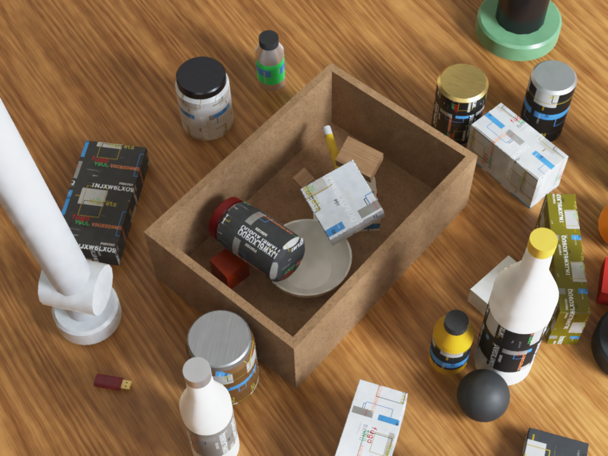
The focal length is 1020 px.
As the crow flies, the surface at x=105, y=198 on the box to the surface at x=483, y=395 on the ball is 24 inches.
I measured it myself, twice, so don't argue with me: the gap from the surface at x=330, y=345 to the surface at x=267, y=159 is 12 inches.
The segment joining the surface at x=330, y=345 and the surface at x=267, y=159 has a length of 12 inches.
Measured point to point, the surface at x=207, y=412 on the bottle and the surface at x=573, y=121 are 31 inches apart.
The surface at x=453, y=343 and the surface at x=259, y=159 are 16 inches apart.
